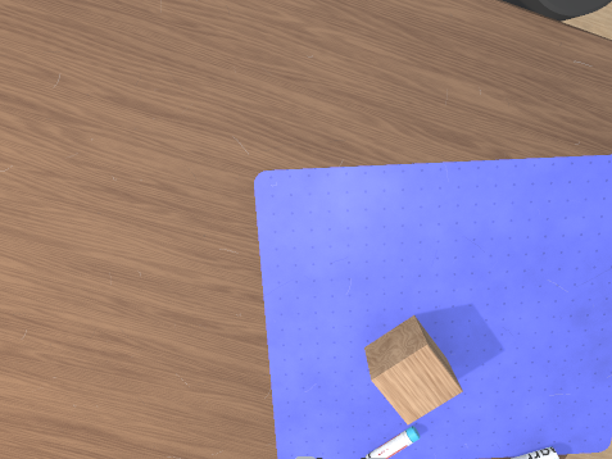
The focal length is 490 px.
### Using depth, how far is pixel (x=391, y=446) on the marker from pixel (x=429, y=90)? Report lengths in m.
0.364 metres

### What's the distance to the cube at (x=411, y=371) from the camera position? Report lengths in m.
0.432 metres

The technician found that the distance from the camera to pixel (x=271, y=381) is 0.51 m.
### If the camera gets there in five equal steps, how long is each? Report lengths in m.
0.102 metres

